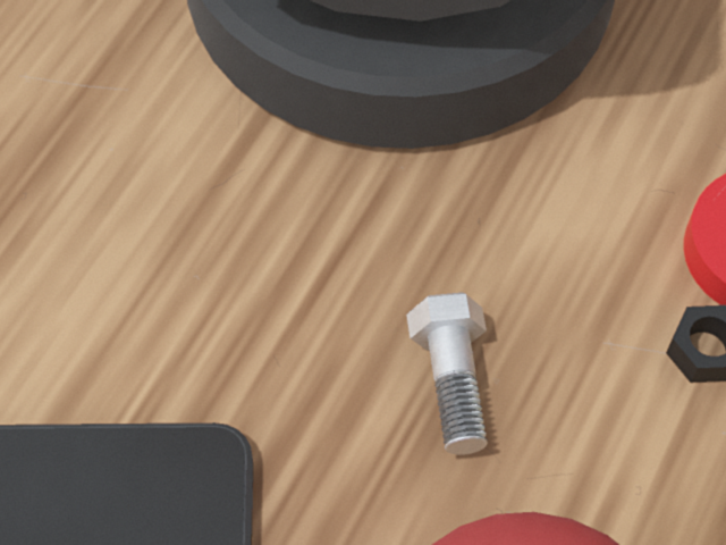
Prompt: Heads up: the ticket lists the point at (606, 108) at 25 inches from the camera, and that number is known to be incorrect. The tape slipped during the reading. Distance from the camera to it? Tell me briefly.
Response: Close to 18.5 inches.

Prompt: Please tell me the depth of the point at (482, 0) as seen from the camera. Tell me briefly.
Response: Approximately 16.1 inches.

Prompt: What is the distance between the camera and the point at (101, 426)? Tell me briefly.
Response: Somewhere near 16.1 inches.

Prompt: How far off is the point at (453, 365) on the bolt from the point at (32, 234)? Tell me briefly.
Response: About 5.3 inches apart.

